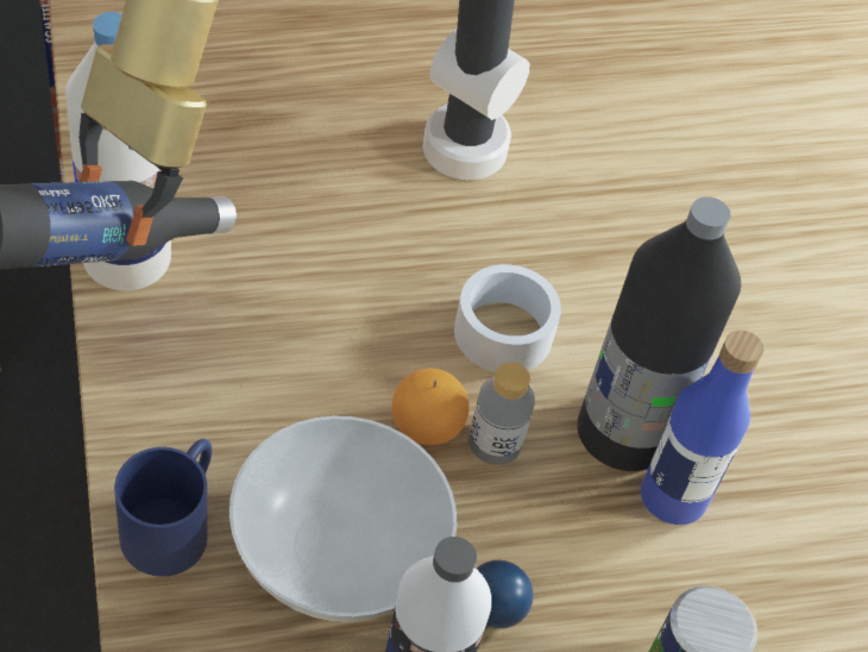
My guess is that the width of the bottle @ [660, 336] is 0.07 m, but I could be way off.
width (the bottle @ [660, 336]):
0.08 m
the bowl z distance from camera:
1.36 m
